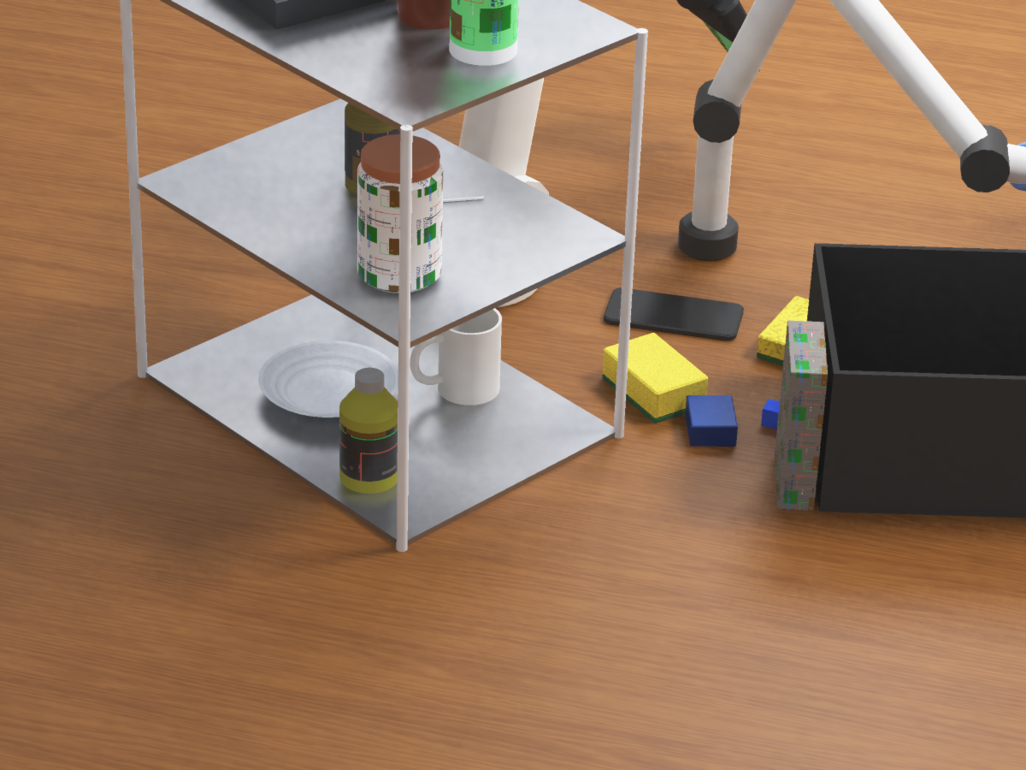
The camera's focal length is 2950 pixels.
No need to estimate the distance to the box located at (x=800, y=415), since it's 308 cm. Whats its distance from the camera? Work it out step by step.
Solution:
Distance from the camera: about 308.0 cm (your figure)
There's nothing to calculate: the depth is 308.0 cm.
